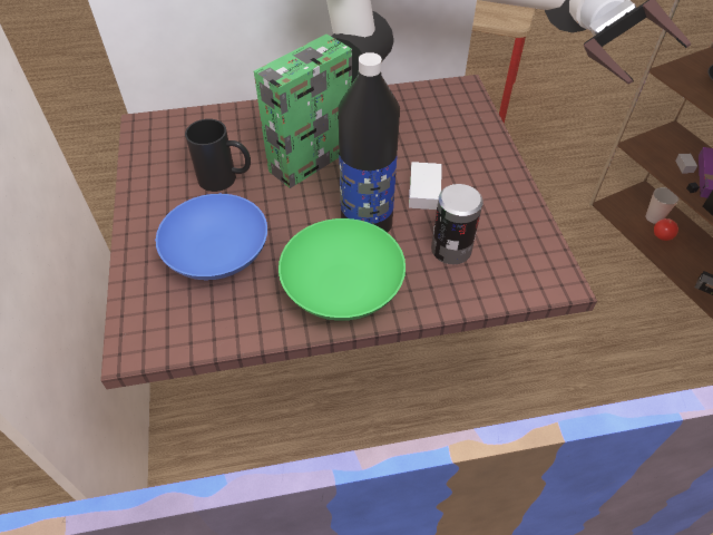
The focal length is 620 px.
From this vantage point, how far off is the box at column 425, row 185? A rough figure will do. 107 centimetres
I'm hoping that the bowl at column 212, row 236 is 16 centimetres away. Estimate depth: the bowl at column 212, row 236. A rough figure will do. 103 centimetres
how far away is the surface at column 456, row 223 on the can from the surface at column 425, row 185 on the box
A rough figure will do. 18 centimetres
